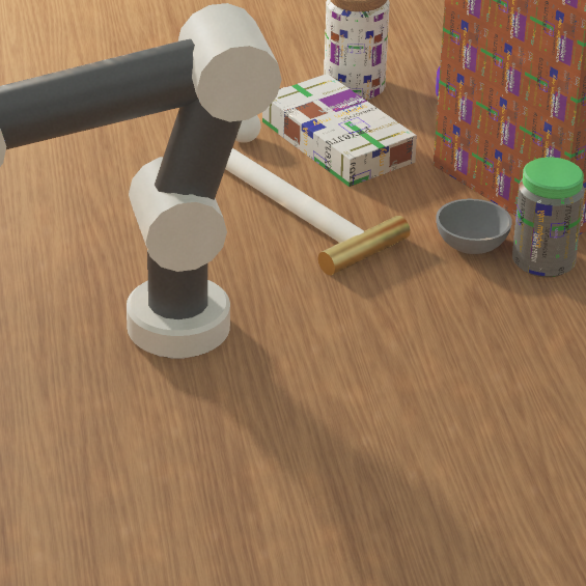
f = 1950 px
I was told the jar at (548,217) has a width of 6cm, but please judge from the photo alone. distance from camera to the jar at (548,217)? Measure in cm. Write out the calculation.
True span ≈ 6.6 cm
Endpoints: (516, 213), (580, 221)
Span in pixels = sqrt((580 - 516)^2 + (221 - 213)^2) = 64 px
Depth = focal length * true span / span in pixels = 1950 * 6.6 / 64 = 201.1 cm
